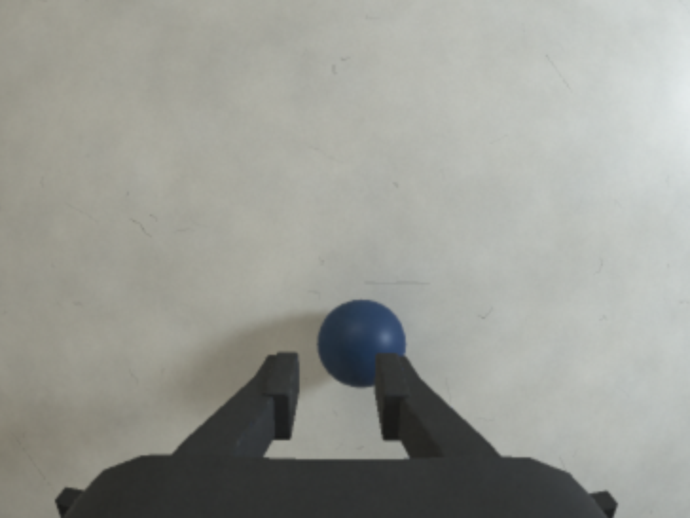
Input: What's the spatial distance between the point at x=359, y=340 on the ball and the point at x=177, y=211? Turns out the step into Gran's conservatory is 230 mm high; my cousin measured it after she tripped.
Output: Roughly 109 mm
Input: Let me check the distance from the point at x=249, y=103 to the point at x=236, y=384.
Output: Roughly 140 mm
